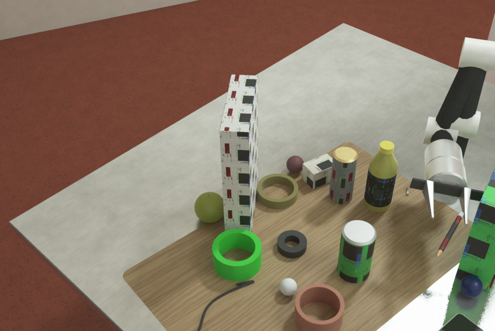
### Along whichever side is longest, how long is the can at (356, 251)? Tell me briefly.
I'd say 132 millimeters.

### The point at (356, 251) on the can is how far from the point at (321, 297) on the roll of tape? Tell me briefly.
114 millimeters or so.

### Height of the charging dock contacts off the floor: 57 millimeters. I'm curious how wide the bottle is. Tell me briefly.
The bottle: about 59 millimeters.

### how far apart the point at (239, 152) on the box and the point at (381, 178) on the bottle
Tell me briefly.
Around 346 millimeters.

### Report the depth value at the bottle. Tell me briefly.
It's 1322 millimeters away.

